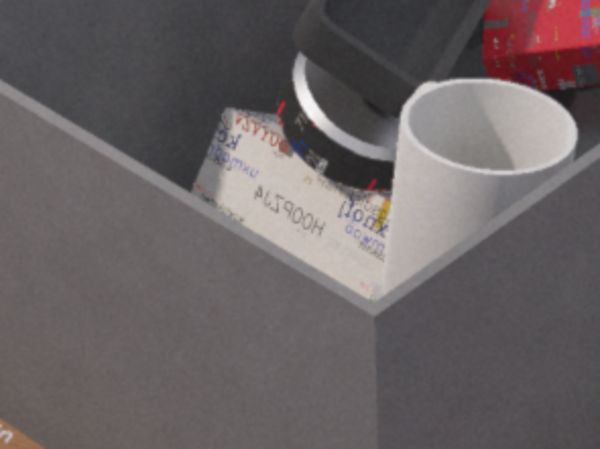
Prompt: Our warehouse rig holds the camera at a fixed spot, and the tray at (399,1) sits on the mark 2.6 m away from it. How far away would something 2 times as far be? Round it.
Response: 5.2 m

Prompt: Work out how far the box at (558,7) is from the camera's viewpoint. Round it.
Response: 2.6 m

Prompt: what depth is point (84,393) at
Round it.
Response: 2.5 m

